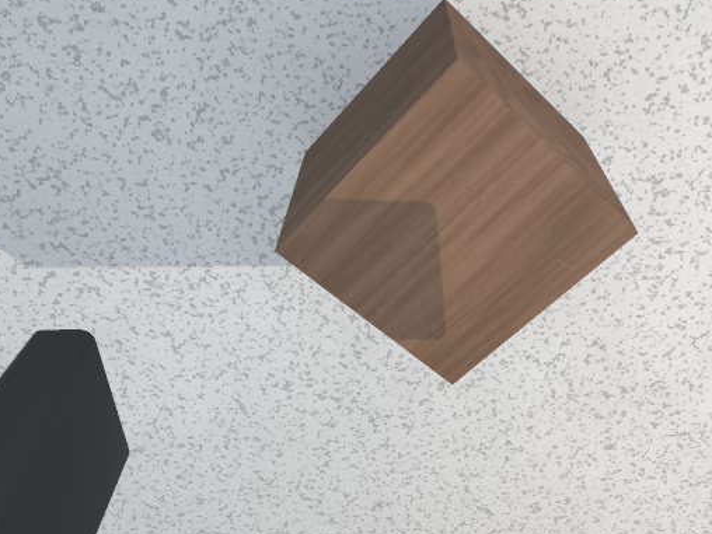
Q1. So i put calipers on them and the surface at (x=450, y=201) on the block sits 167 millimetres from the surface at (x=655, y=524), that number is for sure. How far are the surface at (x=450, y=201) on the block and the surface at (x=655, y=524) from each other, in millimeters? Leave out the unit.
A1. 167

